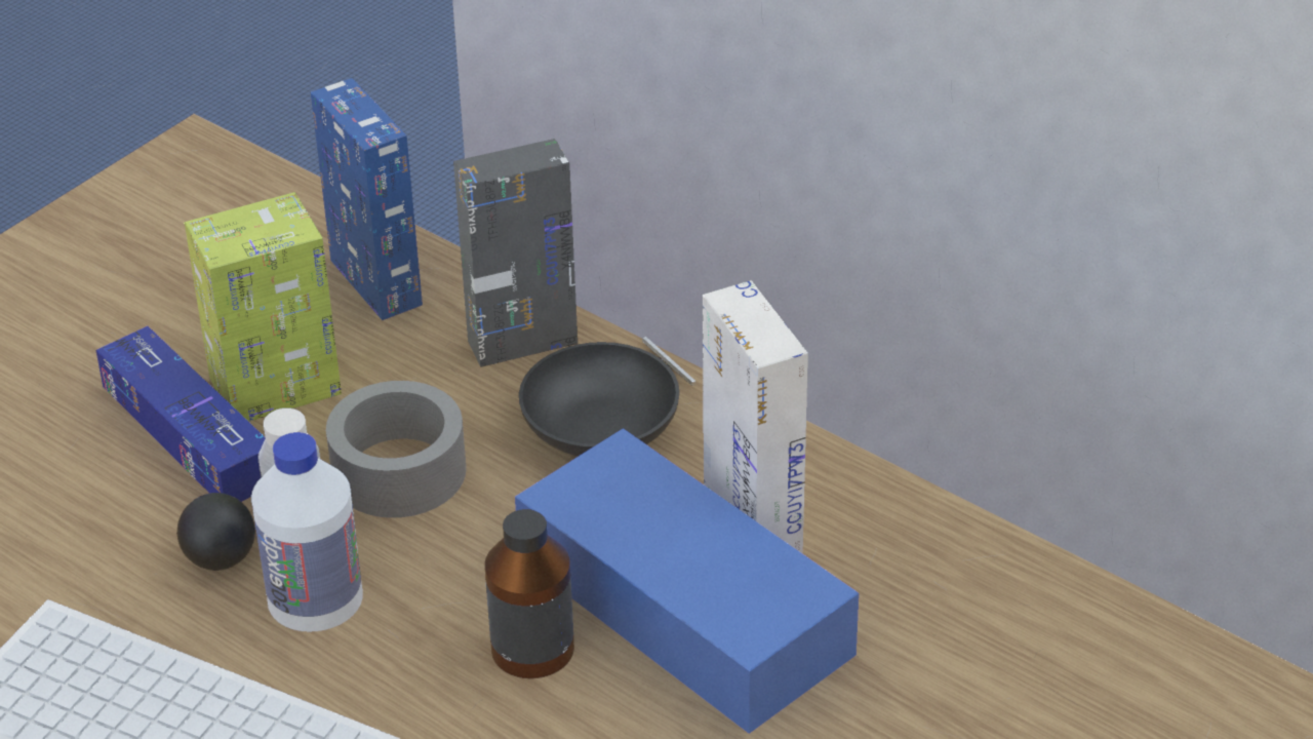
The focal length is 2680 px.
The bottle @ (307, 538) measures 0.07 metres across.
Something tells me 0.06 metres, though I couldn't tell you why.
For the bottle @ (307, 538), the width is 0.07 metres.
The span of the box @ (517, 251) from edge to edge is 0.09 metres.
